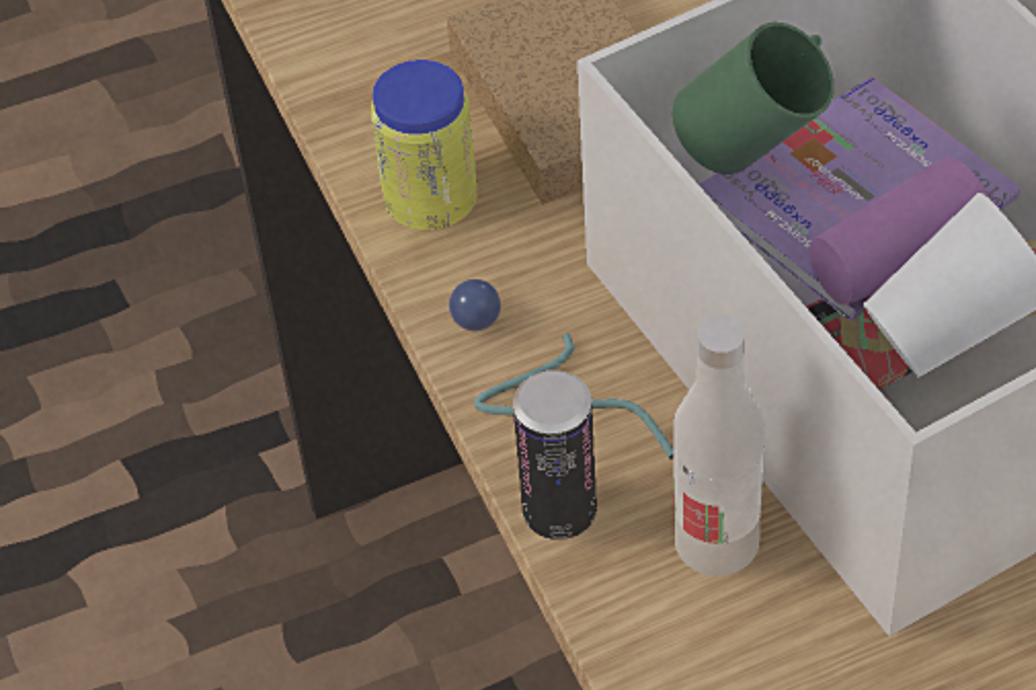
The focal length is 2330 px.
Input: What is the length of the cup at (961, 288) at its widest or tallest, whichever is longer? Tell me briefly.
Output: The longest visible dimension of the cup at (961, 288) is 0.11 m.
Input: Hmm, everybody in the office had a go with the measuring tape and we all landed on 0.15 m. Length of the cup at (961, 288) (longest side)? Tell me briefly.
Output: The span of the cup at (961, 288) along its longest direction is 0.15 m.
